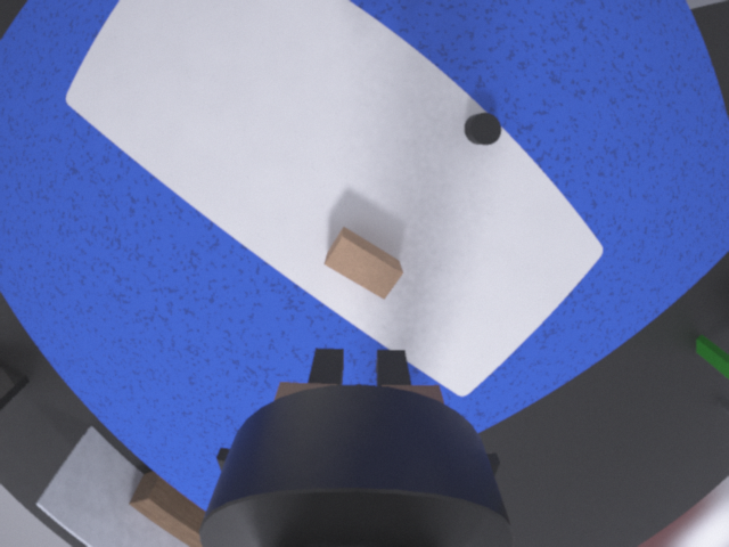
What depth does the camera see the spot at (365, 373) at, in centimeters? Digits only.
40.8

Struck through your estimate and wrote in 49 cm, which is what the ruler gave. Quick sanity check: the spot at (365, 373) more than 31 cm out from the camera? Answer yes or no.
Yes

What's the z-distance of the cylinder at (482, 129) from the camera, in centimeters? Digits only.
35.3

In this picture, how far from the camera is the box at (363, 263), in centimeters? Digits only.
38.4

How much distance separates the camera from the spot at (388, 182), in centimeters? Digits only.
39.8

